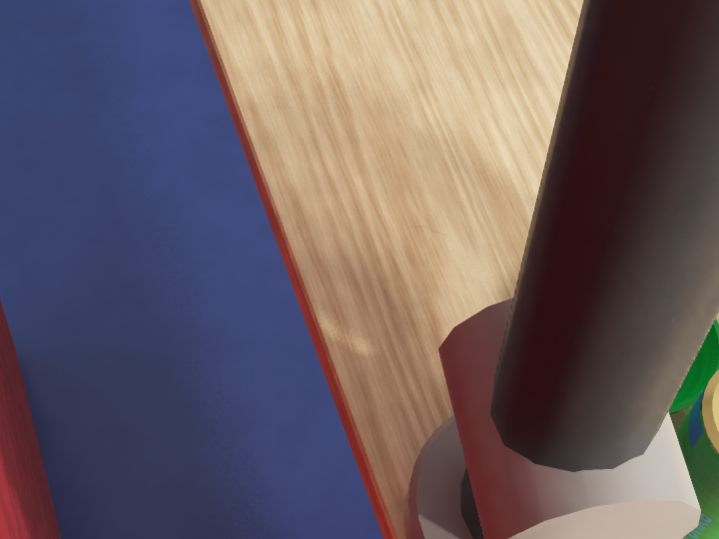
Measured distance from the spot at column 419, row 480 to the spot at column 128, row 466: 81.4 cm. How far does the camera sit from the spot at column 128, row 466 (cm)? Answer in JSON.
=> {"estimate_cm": 150}
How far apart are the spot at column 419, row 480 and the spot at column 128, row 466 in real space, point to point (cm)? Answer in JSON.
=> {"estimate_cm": 81.4}
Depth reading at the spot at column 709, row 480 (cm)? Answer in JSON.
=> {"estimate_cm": 70.9}
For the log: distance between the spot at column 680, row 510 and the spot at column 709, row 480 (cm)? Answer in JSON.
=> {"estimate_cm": 9.3}
